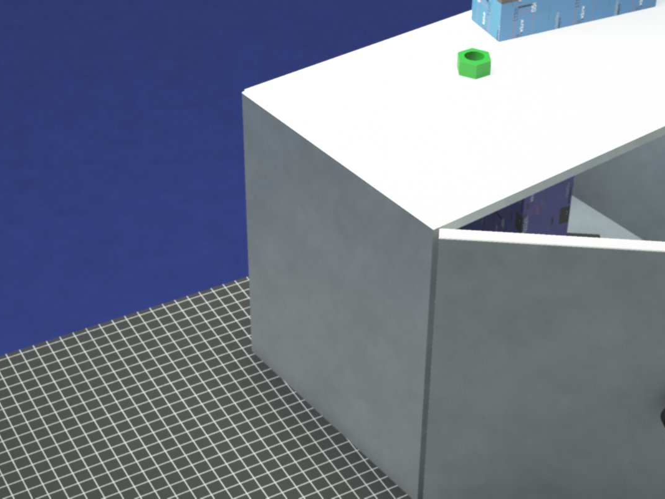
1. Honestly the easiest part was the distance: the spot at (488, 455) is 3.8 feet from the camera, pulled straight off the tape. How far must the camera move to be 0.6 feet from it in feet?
3.2
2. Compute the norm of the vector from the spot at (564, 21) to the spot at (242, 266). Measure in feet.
5.4
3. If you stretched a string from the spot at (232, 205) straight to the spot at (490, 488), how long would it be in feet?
6.3
